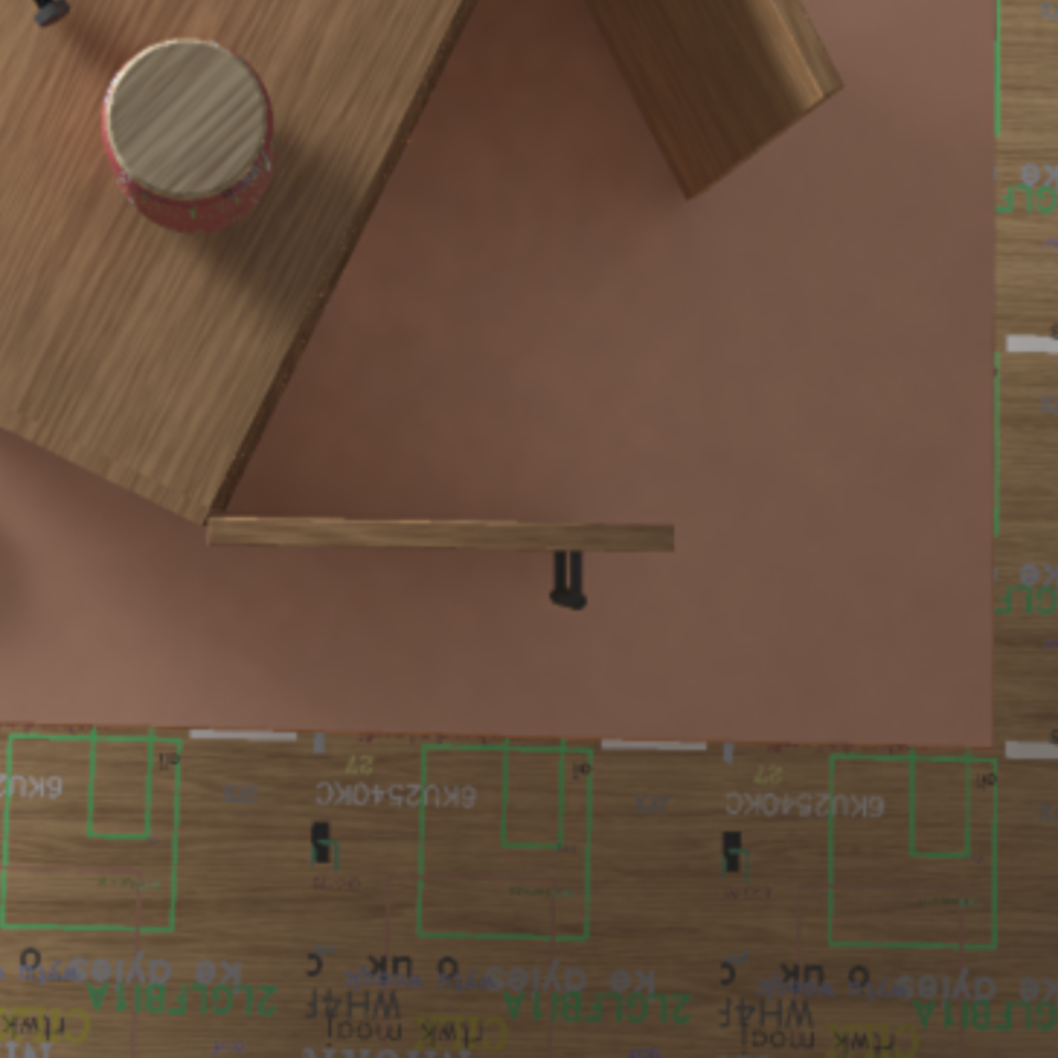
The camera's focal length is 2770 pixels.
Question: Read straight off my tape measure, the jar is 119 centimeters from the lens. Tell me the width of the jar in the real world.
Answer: Roughly 7 centimeters.

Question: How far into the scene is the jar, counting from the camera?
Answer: 119 centimeters.

